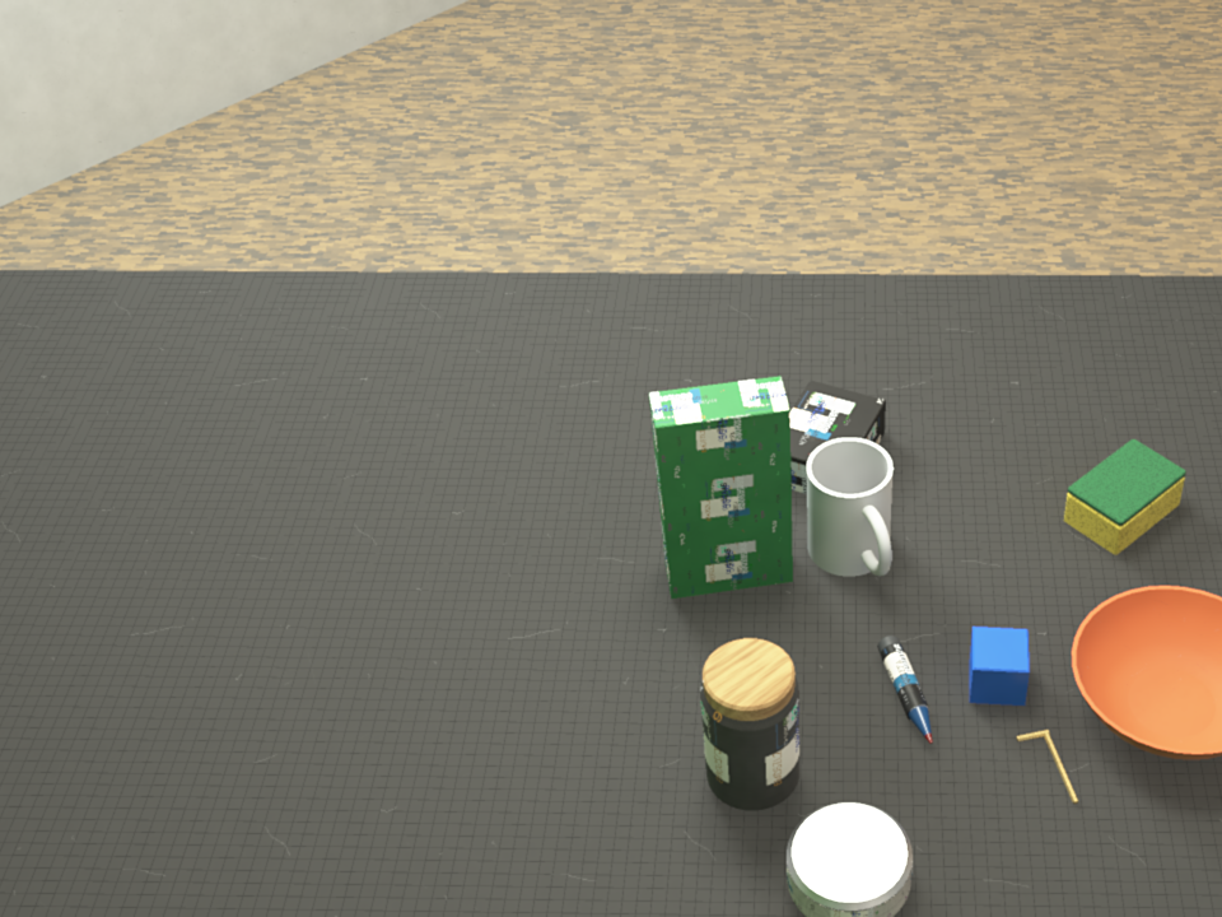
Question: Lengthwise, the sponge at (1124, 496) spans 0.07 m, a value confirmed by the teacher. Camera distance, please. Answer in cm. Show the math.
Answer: Real span ≈ 7.0 cm (your figure)
Edge pixels: (1079, 531), (1168, 459)
Apparent span = √((1168 − 1079)² + (531 − 459)²) = 114 px
Focal length ≈ 1680 px
Distance from the camera = focal length × real span ÷ apparent span = 1680 × 7.0 ÷ 114 = 103.2 cm
